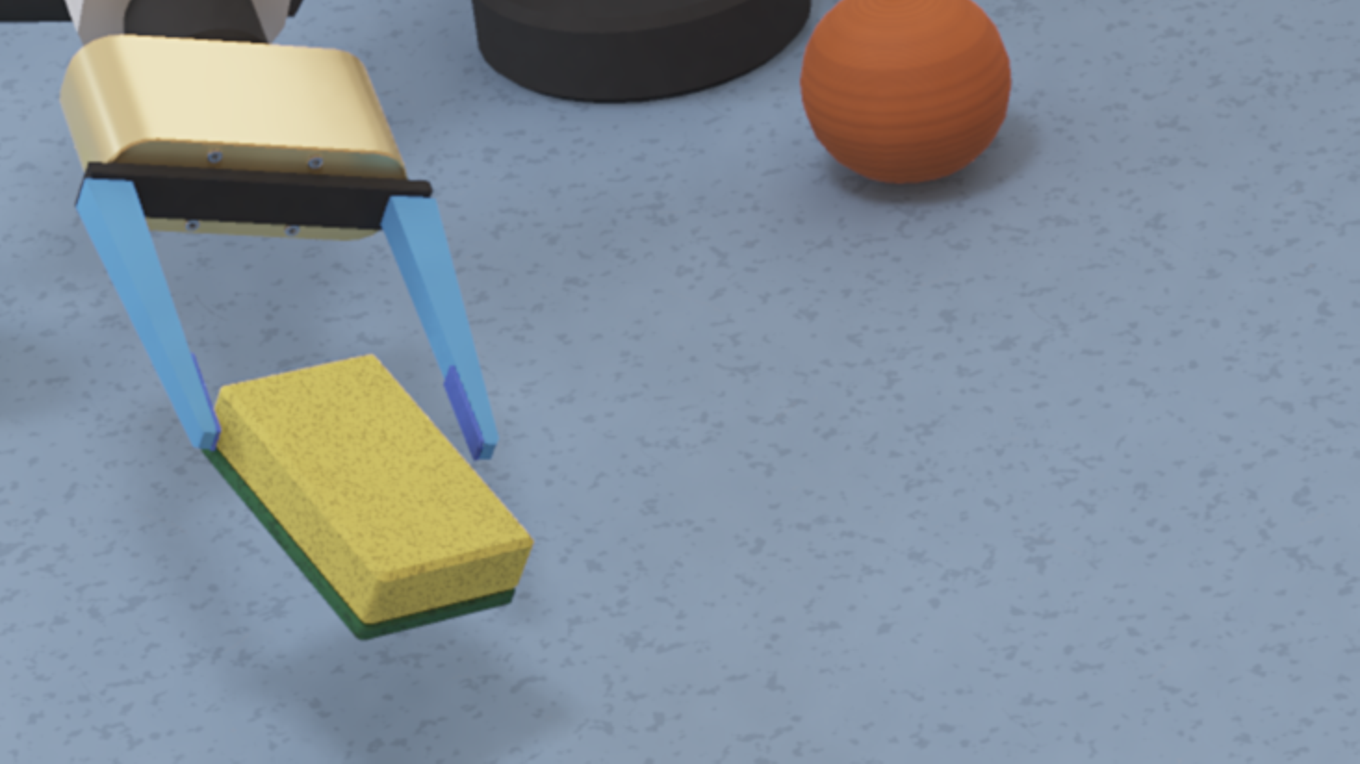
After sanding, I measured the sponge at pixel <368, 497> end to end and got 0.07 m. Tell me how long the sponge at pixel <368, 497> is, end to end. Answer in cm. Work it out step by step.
Physical span ~ 7.0 cm (your figure)
No estimate is needed, so the answer is 7.0 cm.
